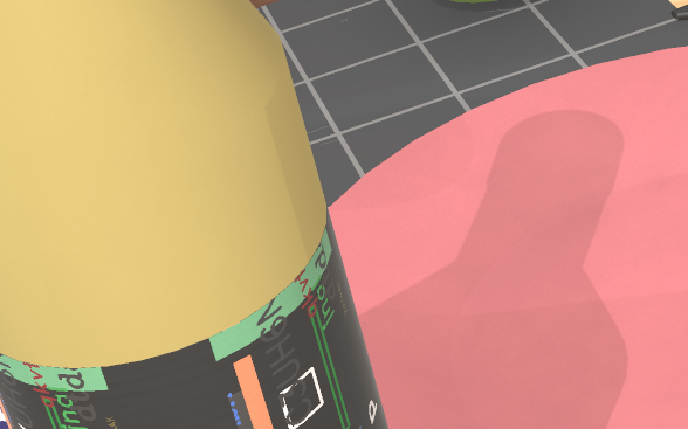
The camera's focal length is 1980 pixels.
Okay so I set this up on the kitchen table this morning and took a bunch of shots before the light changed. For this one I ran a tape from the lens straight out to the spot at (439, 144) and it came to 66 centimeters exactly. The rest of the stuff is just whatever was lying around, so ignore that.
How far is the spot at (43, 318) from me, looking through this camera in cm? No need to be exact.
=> about 36 centimeters
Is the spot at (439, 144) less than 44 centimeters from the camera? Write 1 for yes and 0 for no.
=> 0
